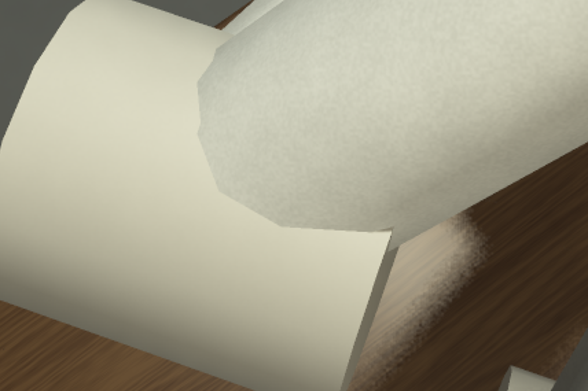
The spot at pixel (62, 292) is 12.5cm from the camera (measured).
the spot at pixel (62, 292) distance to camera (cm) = 12.5
